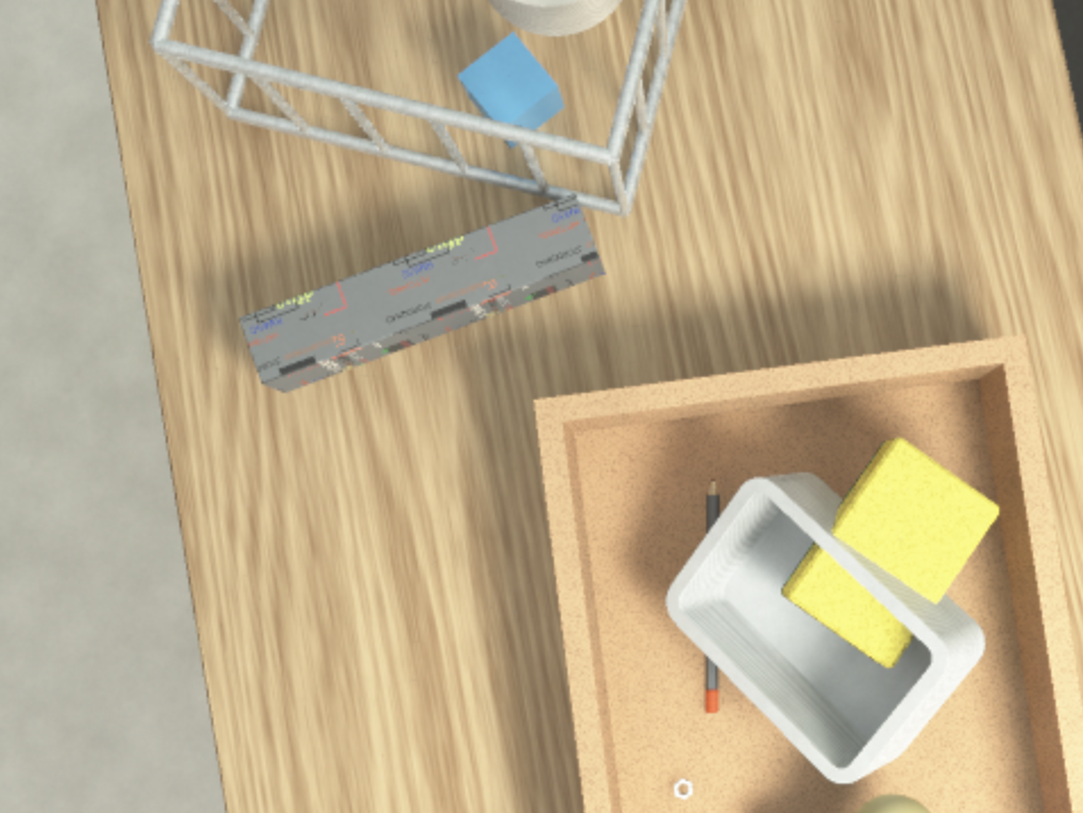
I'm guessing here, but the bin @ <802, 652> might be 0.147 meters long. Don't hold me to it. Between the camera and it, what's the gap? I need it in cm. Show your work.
Physical size ≈ 14.7 cm
Edges: (713, 527), (926, 722)
Size in pixels = √((926 - 713)² + (722 - 527)²) = 289 px
Focal length ≈ 1500 px
Distance from the camera = focal length × physical size / size in pixels = 1500 × 14.7 / 289 = 76.3 cm
